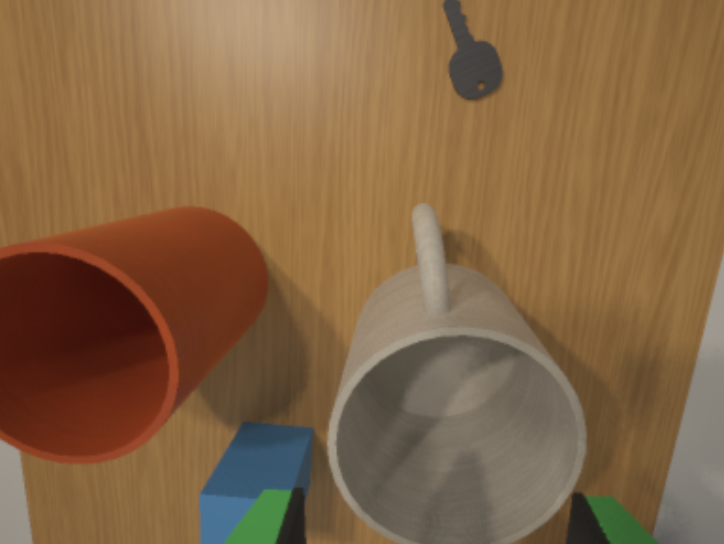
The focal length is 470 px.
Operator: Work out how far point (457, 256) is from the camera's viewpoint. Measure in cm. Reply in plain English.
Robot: I'd say 24.6 cm.
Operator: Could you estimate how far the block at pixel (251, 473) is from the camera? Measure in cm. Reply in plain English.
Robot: 23.6 cm, roughly.
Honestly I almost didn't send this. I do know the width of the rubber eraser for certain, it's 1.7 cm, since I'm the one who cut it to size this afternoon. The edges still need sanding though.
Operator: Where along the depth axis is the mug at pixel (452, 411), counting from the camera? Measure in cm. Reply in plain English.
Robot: 26.3 cm from the camera.
